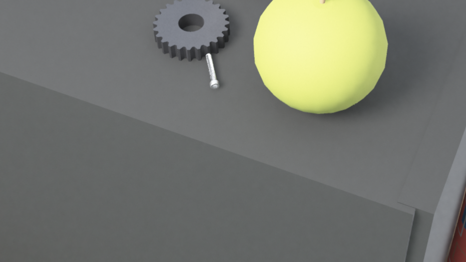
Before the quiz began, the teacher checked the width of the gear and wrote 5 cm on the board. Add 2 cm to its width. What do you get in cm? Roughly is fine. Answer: 7 cm
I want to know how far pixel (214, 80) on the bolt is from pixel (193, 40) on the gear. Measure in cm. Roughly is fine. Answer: roughly 3 cm
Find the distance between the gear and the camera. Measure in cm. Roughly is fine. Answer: roughly 57 cm
